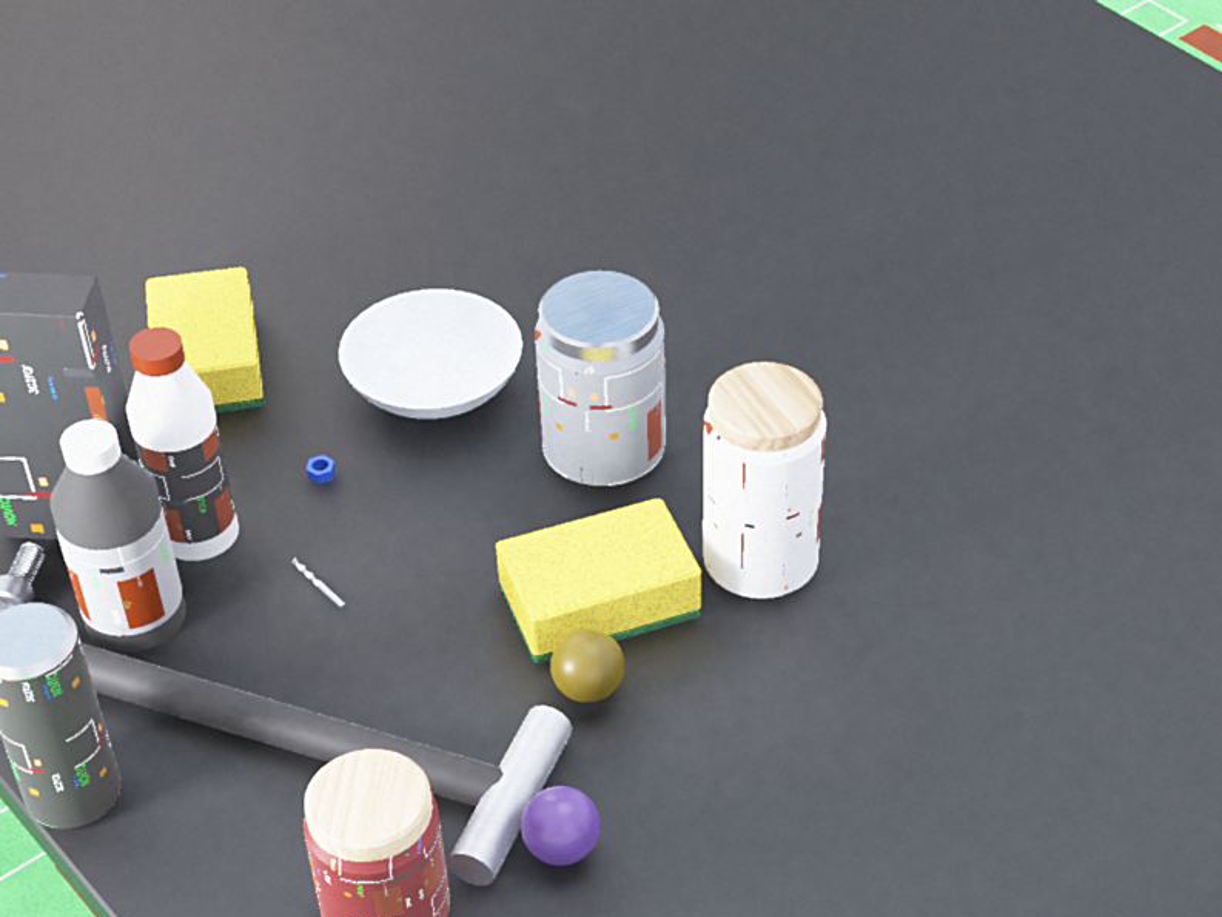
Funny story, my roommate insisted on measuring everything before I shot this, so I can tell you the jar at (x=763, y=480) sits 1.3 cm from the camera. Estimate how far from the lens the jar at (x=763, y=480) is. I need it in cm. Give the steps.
1.3 cm can't be right, so I'll go by the picture.
True size ≈ 14.6 cm
Opposite edges: (765, 362), (765, 597)
Size in the image = 597 − 362 = 235 px
Focal length ≈ 2230 px
Distance from the camera = focal length × true size / size in the image = 2230 × 14.6 / 235 = 138.5 cm
